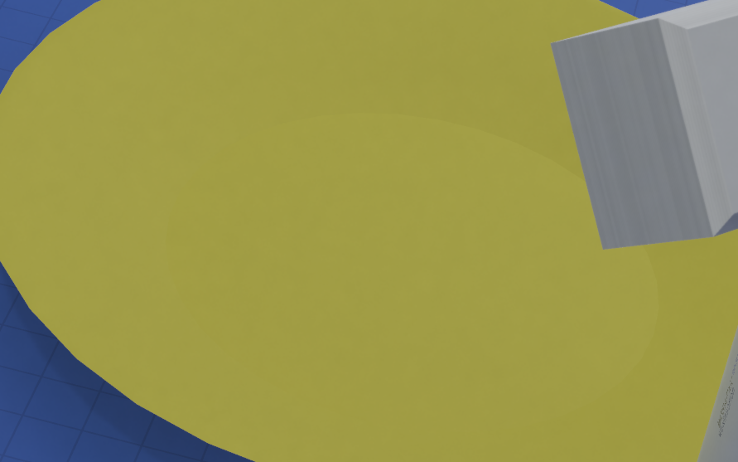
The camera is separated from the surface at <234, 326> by 62.6 centimetres.
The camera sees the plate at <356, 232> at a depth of 66 centimetres.
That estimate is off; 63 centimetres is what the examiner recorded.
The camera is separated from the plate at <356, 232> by 63 centimetres.
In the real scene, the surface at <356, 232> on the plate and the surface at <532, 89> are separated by 7.4 centimetres, point to point.
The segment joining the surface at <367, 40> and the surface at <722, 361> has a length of 13.6 centimetres.
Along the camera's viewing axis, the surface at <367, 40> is 67.9 centimetres out.
